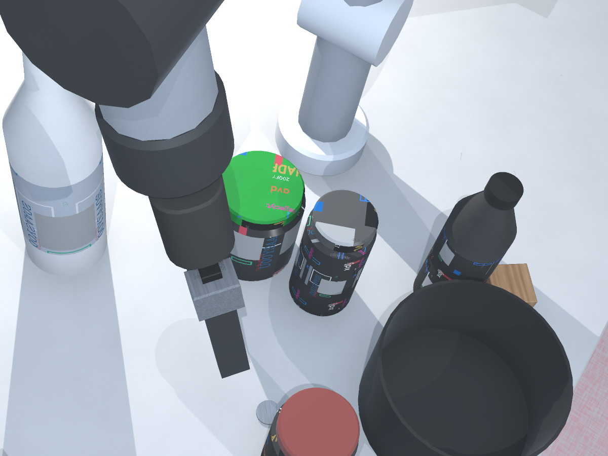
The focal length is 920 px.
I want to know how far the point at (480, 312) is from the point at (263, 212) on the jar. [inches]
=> 8.9
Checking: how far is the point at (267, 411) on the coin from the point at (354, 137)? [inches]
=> 12
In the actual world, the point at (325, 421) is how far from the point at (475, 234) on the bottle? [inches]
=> 8.1
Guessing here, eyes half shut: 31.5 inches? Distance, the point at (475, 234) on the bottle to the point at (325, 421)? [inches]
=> 8.1
